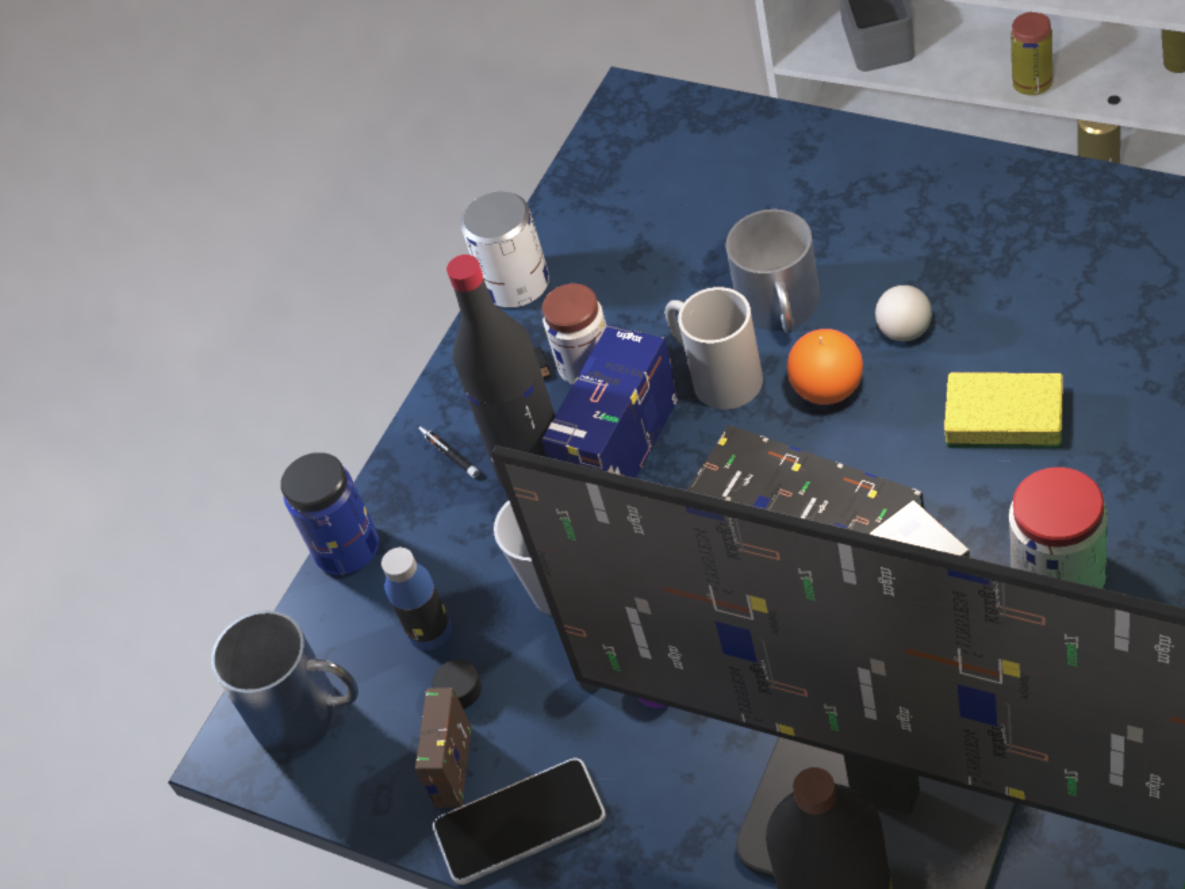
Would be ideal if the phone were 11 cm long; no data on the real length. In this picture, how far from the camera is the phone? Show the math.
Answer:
Real size ≈ 14.8 cm
Edge pixels: (443, 854), (594, 788)
Apparent size = √((594 - 443)² + (854 - 788)²) = 165 px
Focal length ≈ 2070 px
Depth = focal length · real size / apparent size = 2070 · 14.8 / 165 = 185.7 cm
